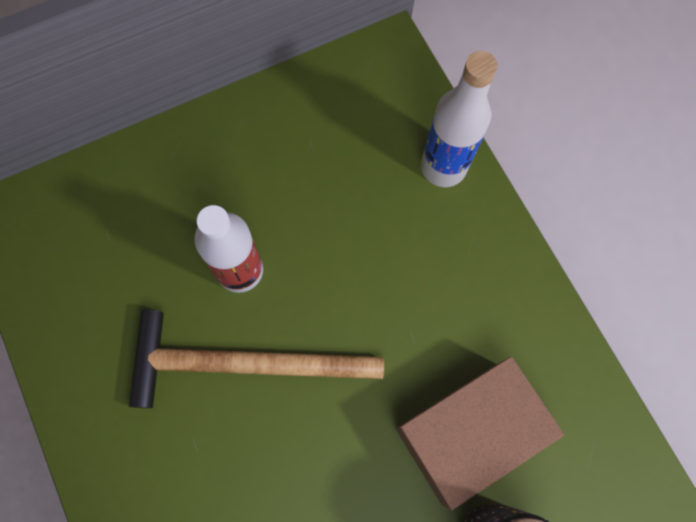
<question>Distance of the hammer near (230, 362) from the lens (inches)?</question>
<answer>Around 29.5 inches</answer>
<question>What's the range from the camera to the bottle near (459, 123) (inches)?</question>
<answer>Around 27.3 inches</answer>
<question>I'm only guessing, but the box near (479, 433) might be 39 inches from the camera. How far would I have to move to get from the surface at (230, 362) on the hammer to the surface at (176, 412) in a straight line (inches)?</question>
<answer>Around 3.4 inches</answer>
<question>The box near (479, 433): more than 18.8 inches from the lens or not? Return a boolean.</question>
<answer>True</answer>
